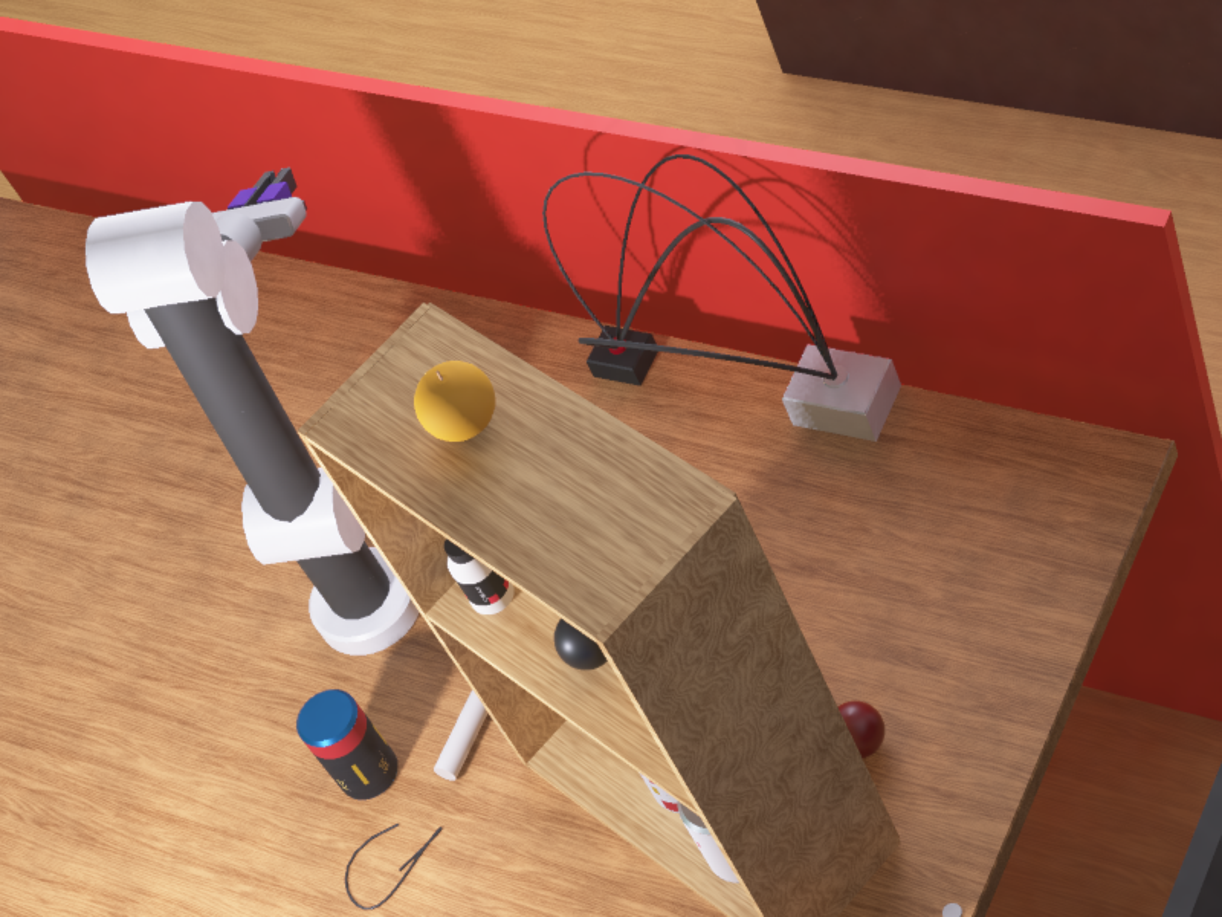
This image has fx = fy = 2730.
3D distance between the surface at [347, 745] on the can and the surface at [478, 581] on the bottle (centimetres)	34
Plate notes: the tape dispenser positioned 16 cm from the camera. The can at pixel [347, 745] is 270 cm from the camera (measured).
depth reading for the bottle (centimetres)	245
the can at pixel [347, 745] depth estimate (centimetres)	270
